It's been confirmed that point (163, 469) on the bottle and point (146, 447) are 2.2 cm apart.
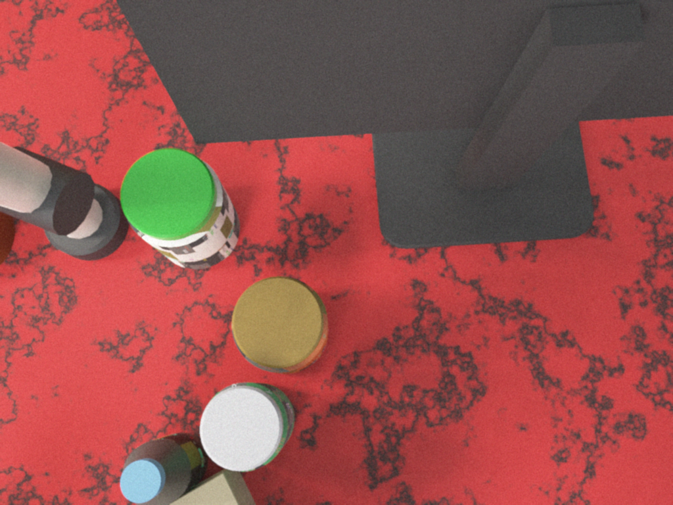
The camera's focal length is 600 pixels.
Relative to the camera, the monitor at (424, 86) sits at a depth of 35.5 cm.
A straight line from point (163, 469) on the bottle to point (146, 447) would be 2.2 cm long.
